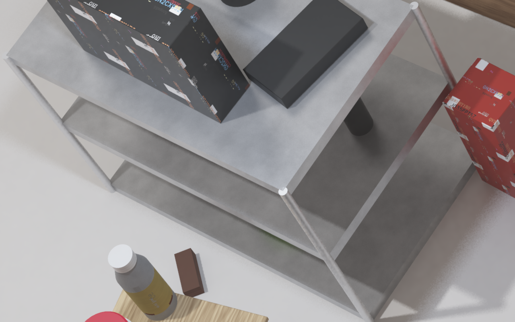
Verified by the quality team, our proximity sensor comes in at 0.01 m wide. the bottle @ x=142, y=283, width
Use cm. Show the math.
Distance ≈ 248.4 cm
Opposite edges: (127, 293), (155, 270)
Apparent size = √((155 − 127)² + (293 − 270)²) = 36 px
Focal length ≈ 2170 px
True size = distance × apparent size / focal length = 248.4 × 36 / 2170 = 4.1 cm
